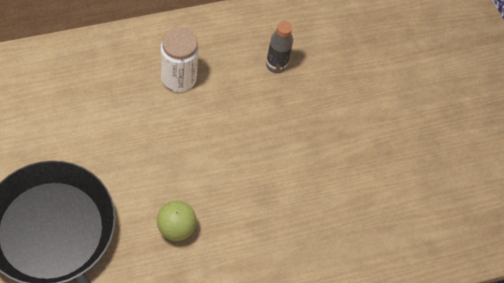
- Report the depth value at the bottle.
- About 1.55 m from the camera.
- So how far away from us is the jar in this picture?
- 1.49 m.
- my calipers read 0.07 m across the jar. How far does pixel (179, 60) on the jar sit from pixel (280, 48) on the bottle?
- It comes to 0.21 m.
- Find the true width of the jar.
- 0.07 m
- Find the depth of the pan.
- Depth: 1.4 m.
